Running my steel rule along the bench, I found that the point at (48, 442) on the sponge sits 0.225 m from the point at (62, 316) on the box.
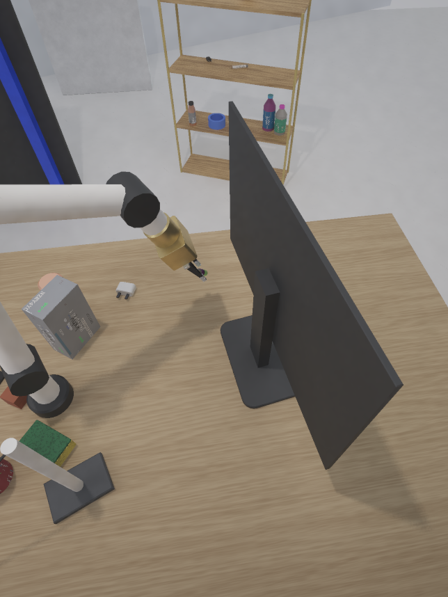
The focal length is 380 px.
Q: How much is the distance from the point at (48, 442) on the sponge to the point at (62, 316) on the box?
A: 0.225 m
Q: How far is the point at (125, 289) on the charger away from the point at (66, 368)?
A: 0.212 m
